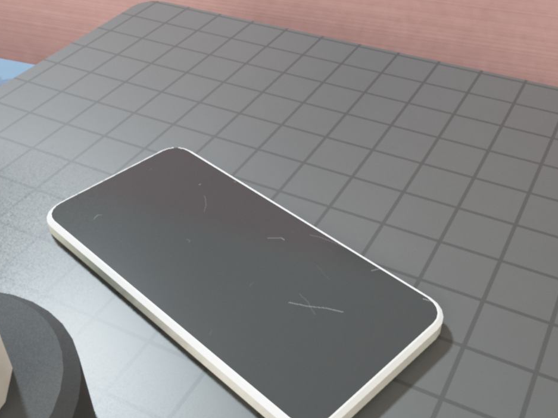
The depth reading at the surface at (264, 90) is 37.9 cm.
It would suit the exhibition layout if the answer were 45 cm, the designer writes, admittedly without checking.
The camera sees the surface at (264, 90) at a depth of 37.9 cm.
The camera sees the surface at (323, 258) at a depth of 26.5 cm.
